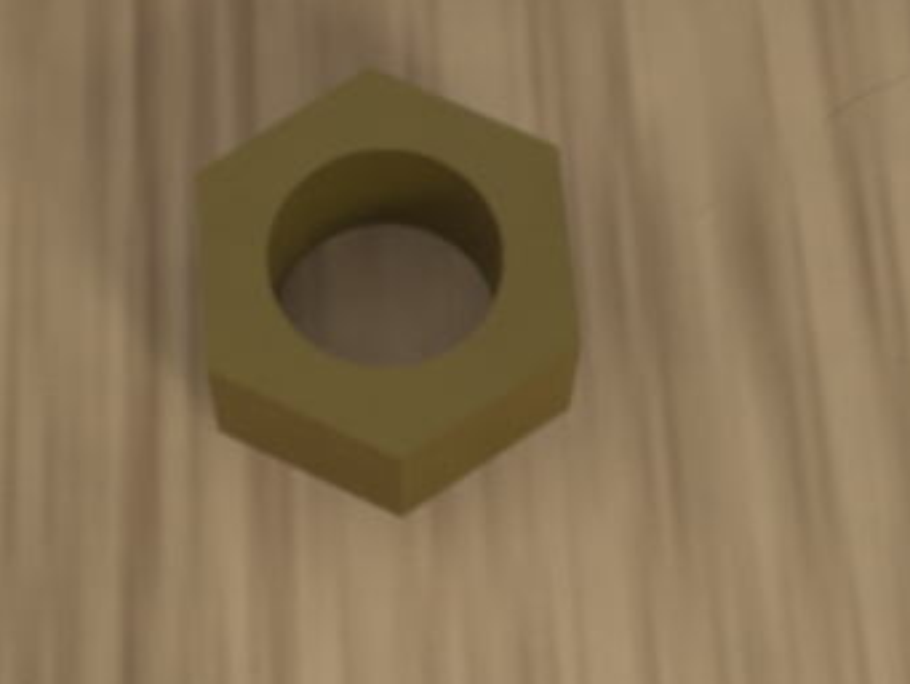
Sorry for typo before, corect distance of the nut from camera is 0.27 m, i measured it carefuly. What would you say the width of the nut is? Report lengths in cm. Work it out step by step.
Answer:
Depth = 27.0 cm (your figure)
Endpoints: (202, 312), (571, 271)
Size in pixels = √((571 - 202)² + (312 - 271)²) = 371 px
Focal length ≈ 2570 px
True size = depth · size in pixels / focal length = 27.0 · 371 / 2570 = 3.9 cm
